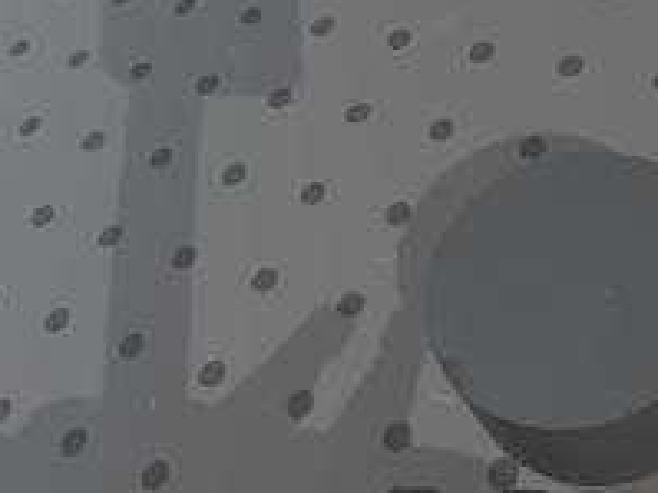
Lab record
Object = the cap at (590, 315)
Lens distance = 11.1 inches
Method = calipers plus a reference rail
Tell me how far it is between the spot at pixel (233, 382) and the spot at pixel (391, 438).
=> Straight line: 2.3 inches.
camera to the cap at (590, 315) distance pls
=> That's given as 11.1 inches.
